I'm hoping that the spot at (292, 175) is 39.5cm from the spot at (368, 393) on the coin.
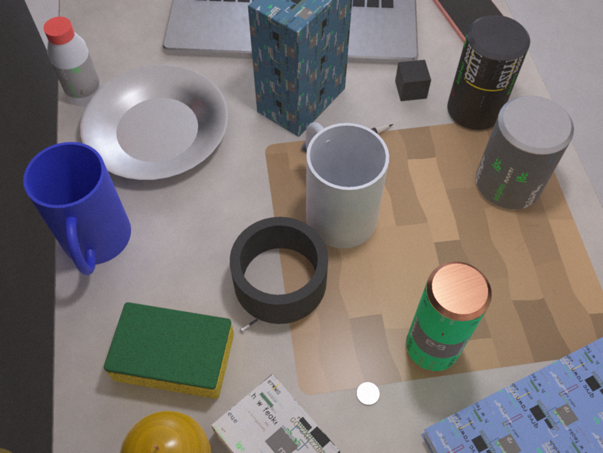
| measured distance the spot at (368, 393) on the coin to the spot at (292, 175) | 26.1cm |
